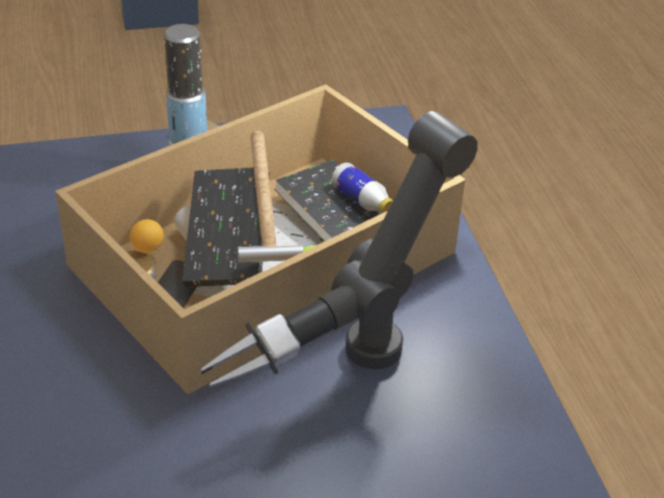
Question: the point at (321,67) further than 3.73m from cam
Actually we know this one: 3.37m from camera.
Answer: No.

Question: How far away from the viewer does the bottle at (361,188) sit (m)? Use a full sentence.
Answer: The bottle at (361,188) has a depth from the camera of 1.78m.

